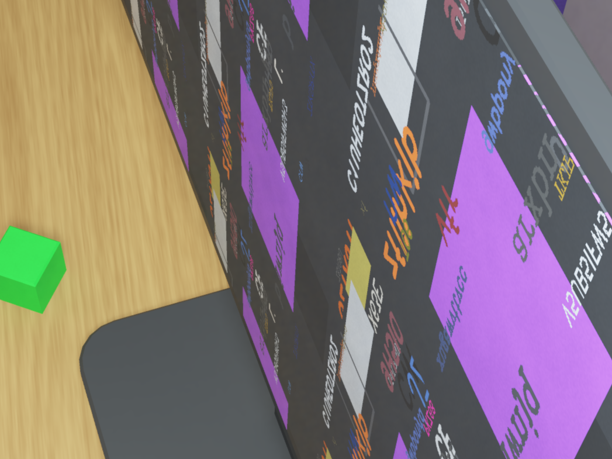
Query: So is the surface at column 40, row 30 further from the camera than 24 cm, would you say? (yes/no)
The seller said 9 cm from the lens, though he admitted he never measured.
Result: yes
